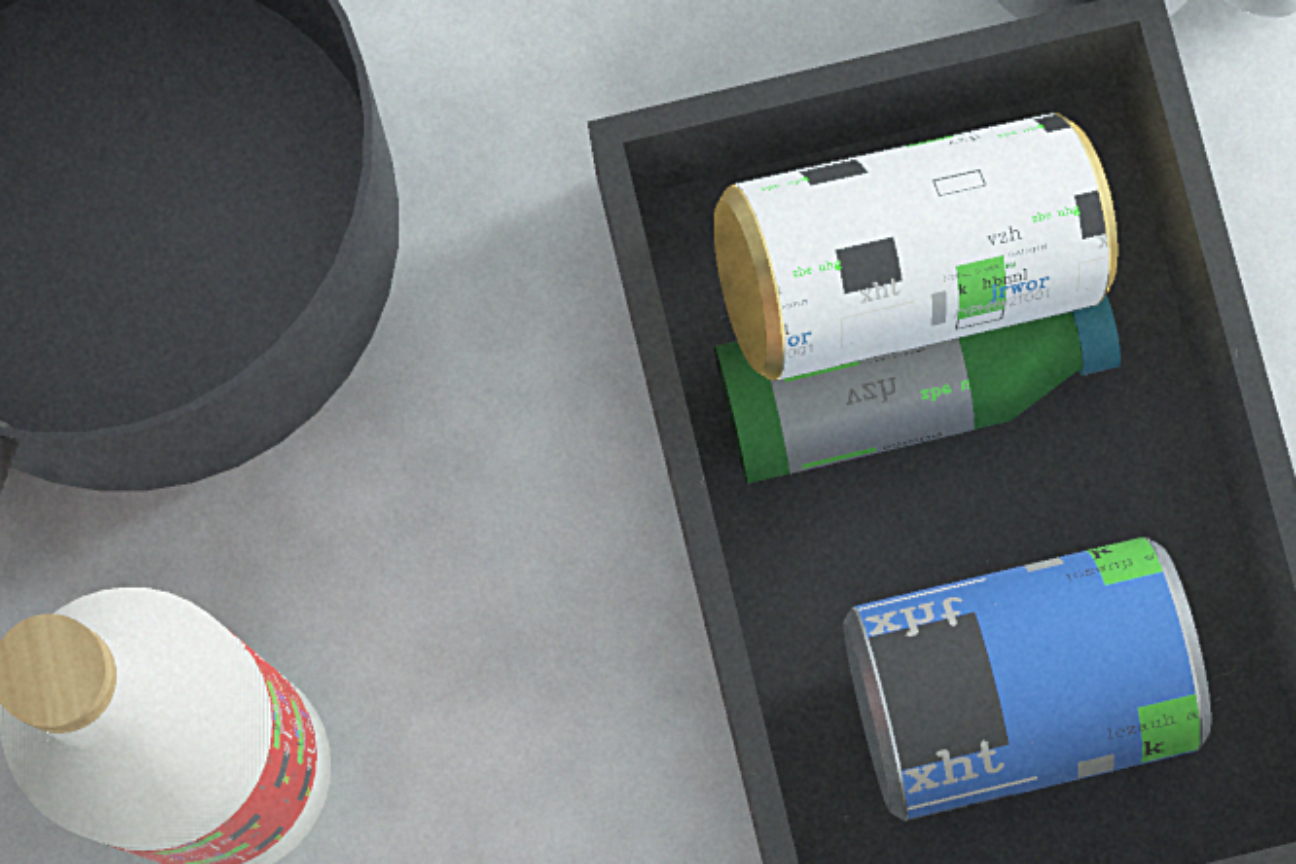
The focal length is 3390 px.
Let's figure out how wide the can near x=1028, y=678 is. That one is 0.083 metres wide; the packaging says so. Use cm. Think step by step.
Actual size ~ 8.3 cm (as stated)
No estimate is needed, so the answer is 8.3 cm.
